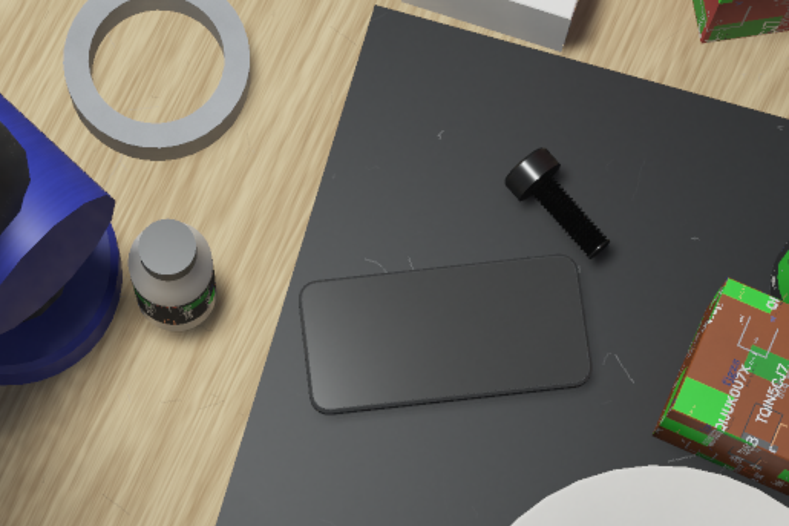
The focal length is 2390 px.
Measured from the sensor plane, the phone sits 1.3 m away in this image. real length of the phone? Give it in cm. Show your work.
Distance ≈ 130.0 cm (from the question)
Endpoints: (303, 349), (584, 318)
Span in the image = sqrt((584 - 303)^2 + (349 - 318)^2) = 283 px
Real span = distance * span in the image / focal length = 130.0 * 283 / 2390 = 15.4 cm
